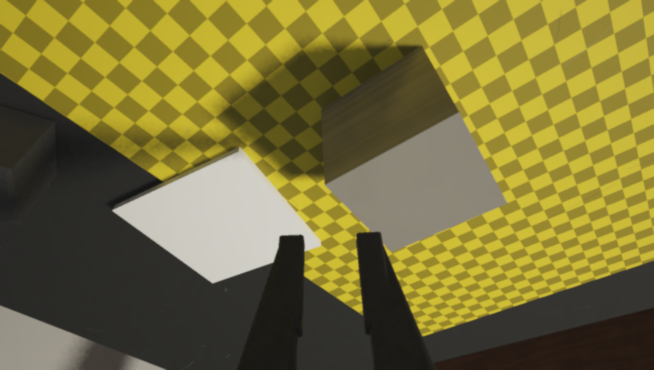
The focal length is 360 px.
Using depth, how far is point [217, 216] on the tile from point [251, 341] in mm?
114 millimetres

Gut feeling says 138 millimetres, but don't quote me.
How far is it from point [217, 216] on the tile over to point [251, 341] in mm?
114 millimetres

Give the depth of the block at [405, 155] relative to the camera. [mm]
121 millimetres

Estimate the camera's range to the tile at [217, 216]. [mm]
207 millimetres

